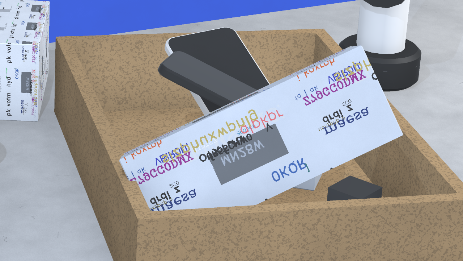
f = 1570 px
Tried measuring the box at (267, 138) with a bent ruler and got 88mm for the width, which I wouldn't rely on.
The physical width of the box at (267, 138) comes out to 78mm.
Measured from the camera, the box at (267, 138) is 1168mm away.
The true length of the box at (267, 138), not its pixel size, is 195mm.
